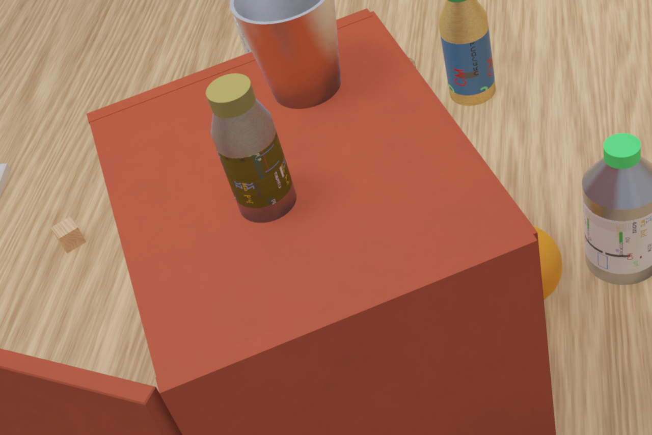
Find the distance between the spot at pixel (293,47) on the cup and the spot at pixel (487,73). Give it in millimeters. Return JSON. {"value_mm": 416}
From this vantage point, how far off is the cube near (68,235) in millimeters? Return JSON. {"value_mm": 1082}
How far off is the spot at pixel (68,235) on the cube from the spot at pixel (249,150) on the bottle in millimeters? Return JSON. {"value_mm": 482}
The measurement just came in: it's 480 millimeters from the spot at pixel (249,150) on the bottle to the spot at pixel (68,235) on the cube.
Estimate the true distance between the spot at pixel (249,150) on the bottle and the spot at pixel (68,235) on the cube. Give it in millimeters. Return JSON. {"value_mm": 480}
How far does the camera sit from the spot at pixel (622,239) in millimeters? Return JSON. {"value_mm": 860}
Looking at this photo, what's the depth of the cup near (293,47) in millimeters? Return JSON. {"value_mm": 736}
